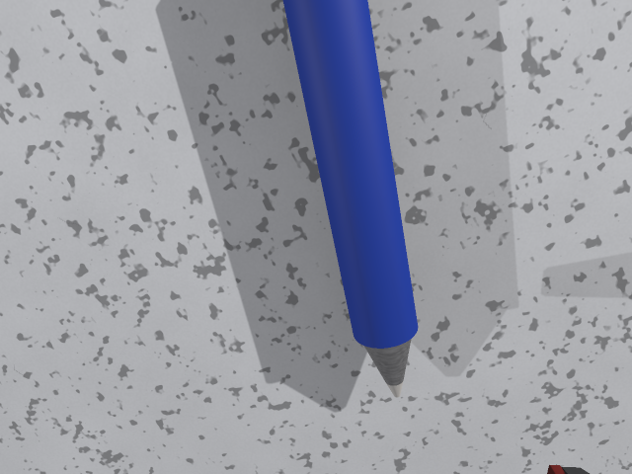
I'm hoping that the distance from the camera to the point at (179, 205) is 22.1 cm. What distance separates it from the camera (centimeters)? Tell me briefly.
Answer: Roughly 13.3 cm.
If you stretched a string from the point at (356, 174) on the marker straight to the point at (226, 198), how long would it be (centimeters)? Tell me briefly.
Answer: I'd say 4.1 cm.
